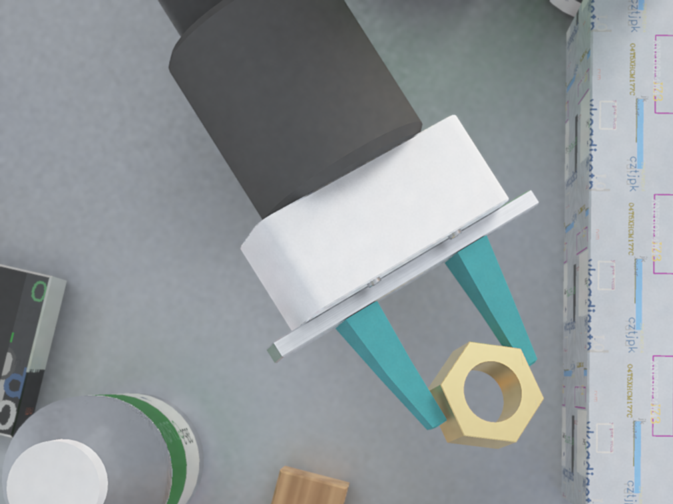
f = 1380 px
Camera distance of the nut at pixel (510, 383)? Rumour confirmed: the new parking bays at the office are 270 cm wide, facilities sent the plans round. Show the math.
Physical size ~ 3.4 cm
Edge pixels: (443, 414), (532, 374)
Size in the image = sqrt((532 - 443)**2 + (414 - 374)**2) = 98 px
Depth = focal length * physical size / size in the image = 1380 * 3.4 / 98 = 47.9 cm
